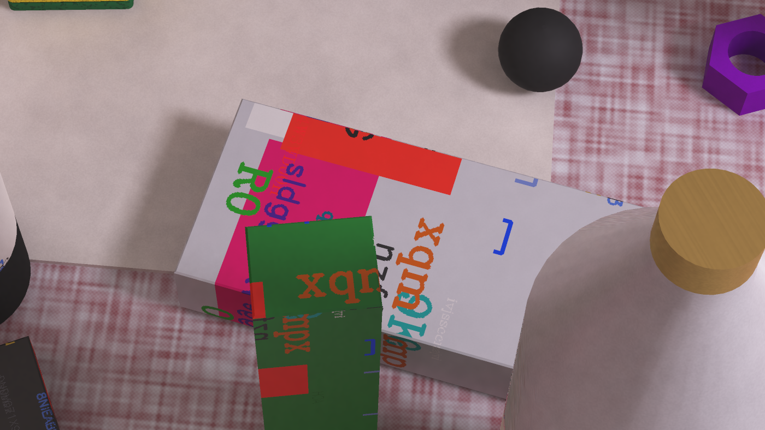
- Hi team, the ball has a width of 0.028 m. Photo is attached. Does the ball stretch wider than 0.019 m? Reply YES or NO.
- YES
